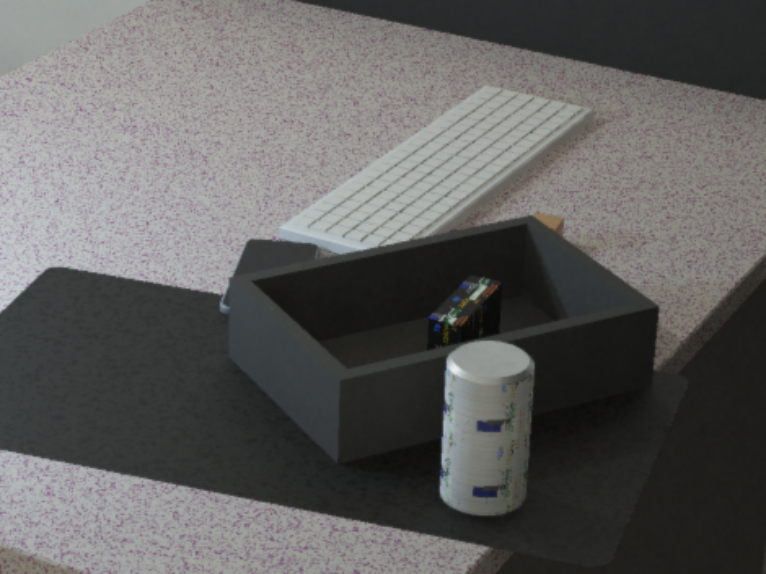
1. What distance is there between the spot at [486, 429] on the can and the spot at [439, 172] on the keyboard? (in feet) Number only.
2.1
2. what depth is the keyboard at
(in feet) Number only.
7.7
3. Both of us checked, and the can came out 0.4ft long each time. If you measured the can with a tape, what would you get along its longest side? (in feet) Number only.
0.4
